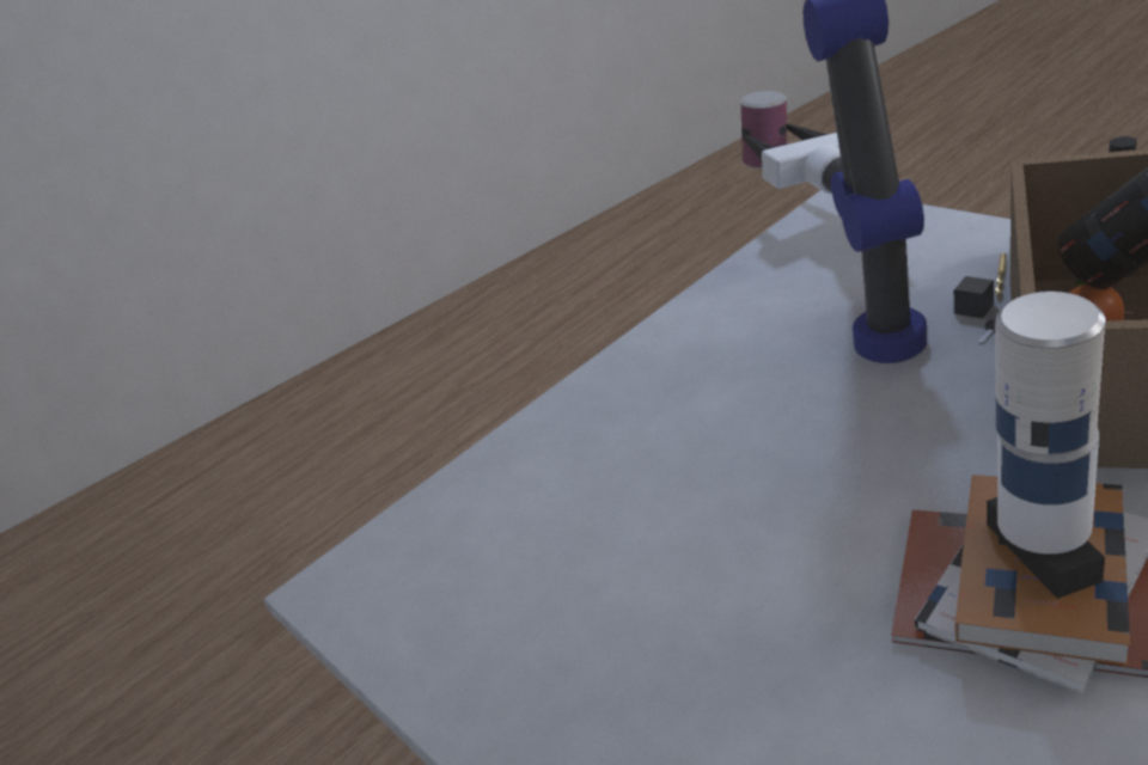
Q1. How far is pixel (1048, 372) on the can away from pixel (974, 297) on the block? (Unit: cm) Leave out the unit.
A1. 55.6

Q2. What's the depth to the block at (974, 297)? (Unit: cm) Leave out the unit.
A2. 125

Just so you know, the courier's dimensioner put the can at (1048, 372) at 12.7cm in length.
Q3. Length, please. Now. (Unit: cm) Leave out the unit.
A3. 12.7

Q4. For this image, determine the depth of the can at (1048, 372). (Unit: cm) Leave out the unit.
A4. 73.3

